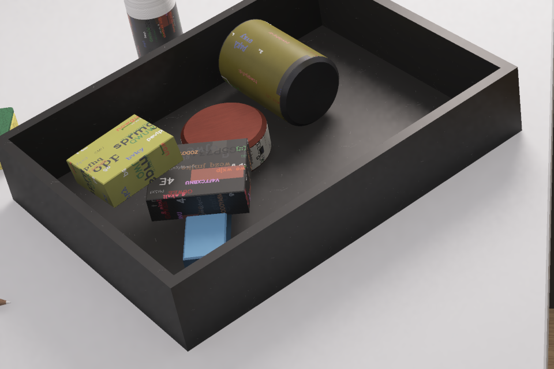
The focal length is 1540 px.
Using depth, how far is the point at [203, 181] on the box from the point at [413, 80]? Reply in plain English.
Roughly 0.28 m.
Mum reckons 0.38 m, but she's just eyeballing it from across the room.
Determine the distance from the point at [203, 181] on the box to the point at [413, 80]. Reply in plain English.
0.28 m or so.
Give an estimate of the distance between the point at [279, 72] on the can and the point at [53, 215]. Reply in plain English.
Roughly 0.26 m.
